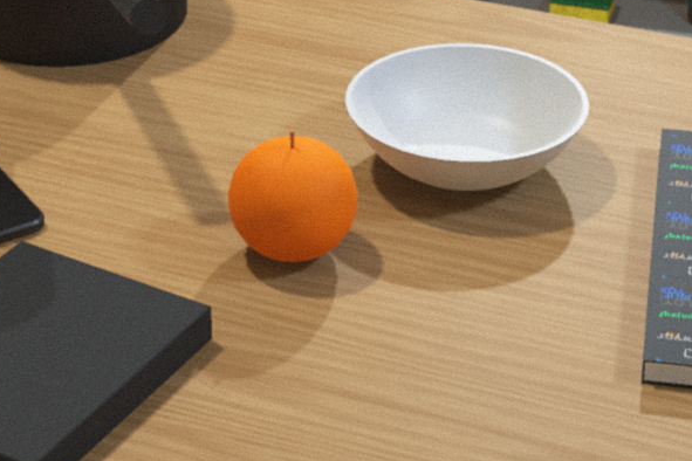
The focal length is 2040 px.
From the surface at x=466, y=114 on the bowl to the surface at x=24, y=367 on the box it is 372 millimeters.
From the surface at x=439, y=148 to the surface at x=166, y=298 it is 244 millimeters.
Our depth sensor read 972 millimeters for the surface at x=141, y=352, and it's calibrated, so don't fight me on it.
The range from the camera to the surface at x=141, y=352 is 972 millimeters.
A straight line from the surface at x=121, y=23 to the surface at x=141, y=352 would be 341 millimeters long.
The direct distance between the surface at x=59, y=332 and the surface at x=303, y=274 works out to 145 millimeters.
